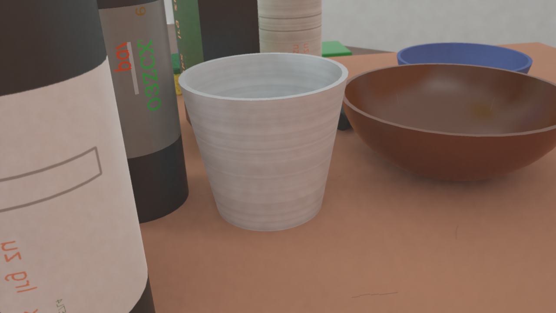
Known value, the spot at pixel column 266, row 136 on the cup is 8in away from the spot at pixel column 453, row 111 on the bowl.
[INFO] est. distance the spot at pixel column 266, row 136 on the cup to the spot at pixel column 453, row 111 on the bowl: 8in
